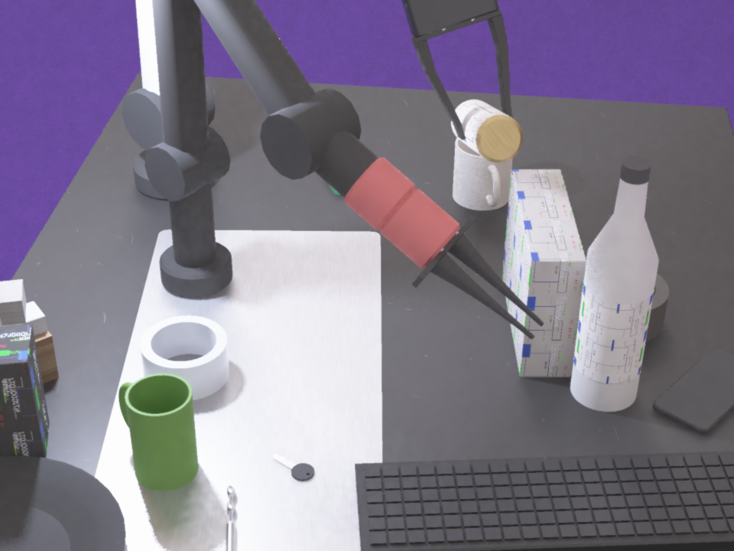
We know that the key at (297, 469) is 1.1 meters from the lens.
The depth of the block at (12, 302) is 1.15 meters.
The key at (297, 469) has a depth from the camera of 1.1 meters.
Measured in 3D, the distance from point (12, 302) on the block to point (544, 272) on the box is 0.48 meters.
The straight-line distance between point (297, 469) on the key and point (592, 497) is 0.25 meters.
